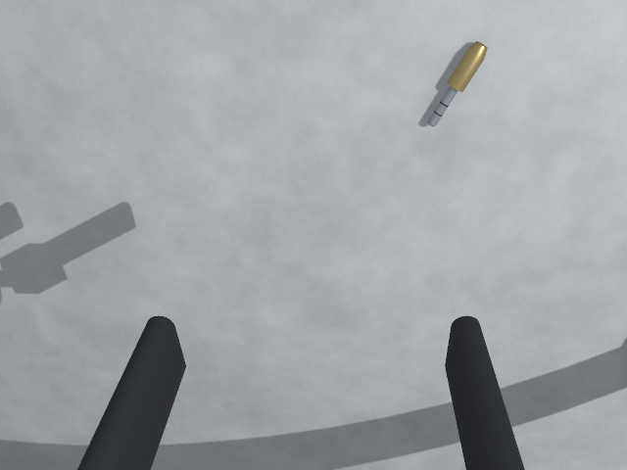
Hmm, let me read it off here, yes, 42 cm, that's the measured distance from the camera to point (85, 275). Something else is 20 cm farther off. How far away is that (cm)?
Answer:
It works out to 62 cm.
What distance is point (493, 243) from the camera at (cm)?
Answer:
The range from the camera to point (493, 243) is 36.2 cm.
